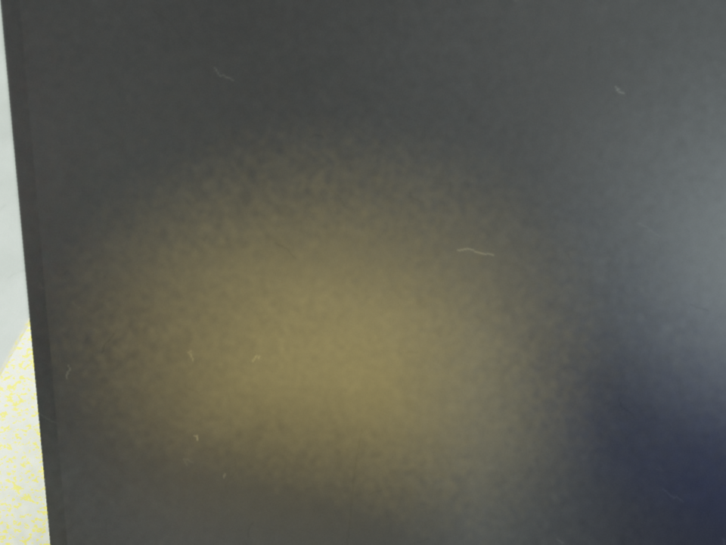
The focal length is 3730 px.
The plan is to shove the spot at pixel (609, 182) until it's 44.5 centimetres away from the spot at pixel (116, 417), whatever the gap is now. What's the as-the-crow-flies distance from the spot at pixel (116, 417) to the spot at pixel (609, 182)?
about 9.9 centimetres
